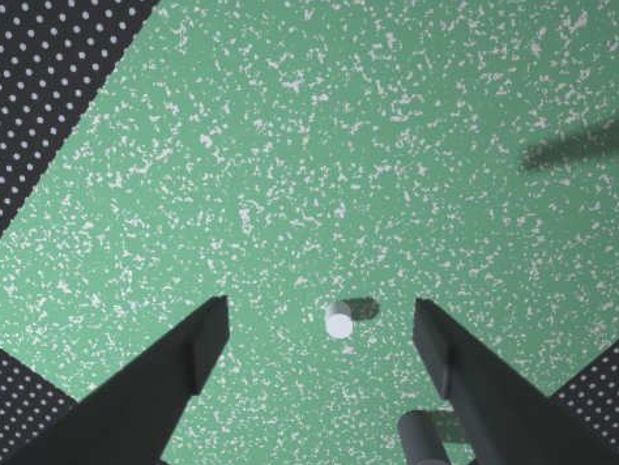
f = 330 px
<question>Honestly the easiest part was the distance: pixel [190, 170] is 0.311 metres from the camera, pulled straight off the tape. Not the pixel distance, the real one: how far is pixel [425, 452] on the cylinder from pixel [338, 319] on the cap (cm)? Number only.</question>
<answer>14.9</answer>
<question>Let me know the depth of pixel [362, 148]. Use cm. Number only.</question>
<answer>30</answer>
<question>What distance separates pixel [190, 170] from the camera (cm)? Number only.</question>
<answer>31.1</answer>
